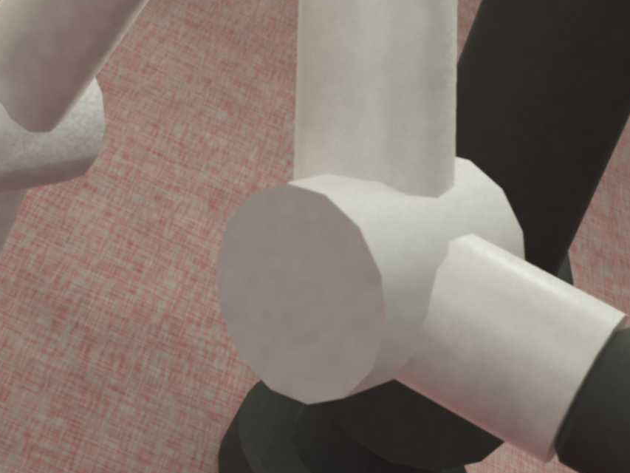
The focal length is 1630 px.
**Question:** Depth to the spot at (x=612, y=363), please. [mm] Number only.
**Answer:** 438

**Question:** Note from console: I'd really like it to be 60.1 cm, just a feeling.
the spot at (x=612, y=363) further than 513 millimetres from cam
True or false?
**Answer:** False.

